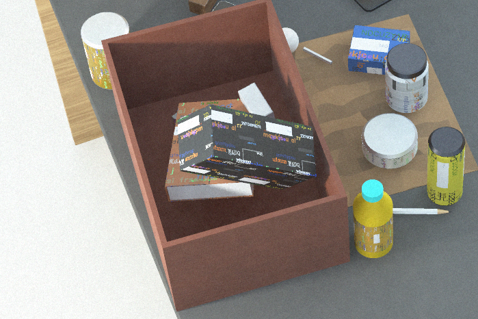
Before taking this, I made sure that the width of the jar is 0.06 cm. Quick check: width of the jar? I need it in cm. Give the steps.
0.06 cm can't be right, so I'll go by the picture.
Distance ≈ 243.9 cm
Opposite edges: (385, 78), (427, 78)
Size in the image = 427 − 385 = 42 px
Focal length ≈ 1610 px
Physical size = distance × size in the image / focal length = 243.9 × 42 / 1610 = 6.4 cm
